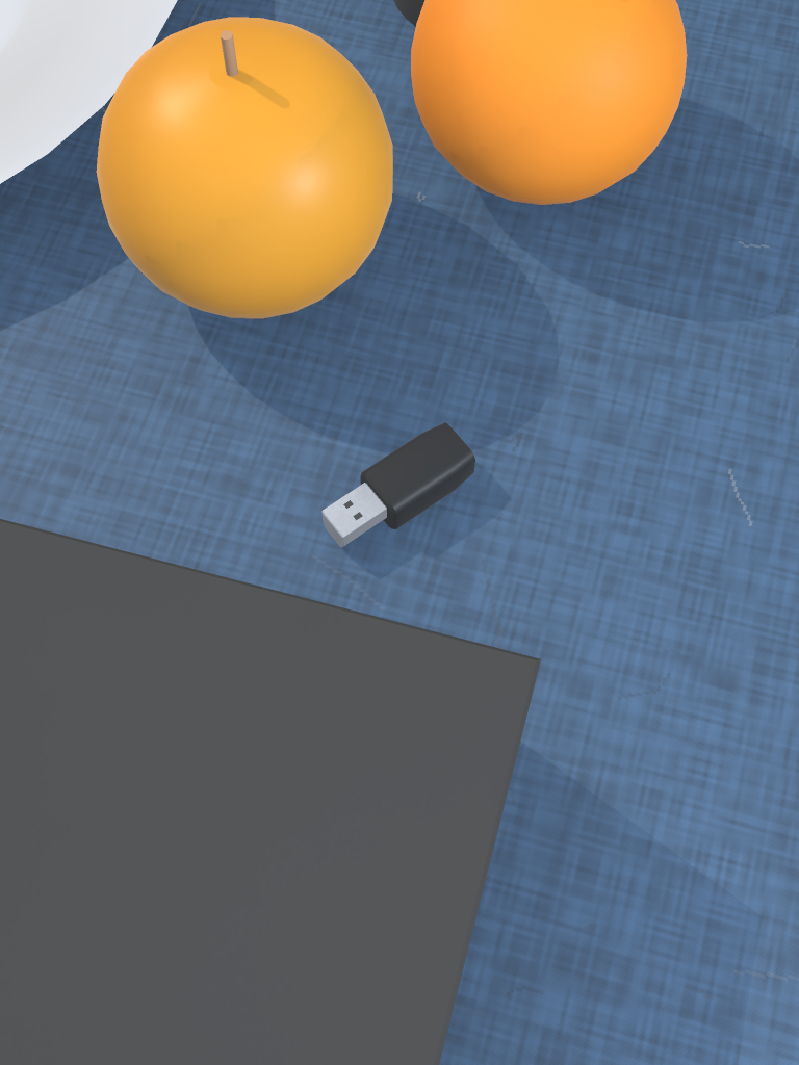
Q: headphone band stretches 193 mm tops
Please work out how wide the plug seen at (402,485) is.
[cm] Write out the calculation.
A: Depth ~ 30.6 cm
Opposite edges: (379, 461), (416, 516)
Apparent size = sqrt((416 - 379)**2 + (516 - 461)**2) = 66 px
Focal length ~ 1390 px
Actual size = depth * apparent size / focal length = 30.6 * 66 / 1390 = 1.5 cm
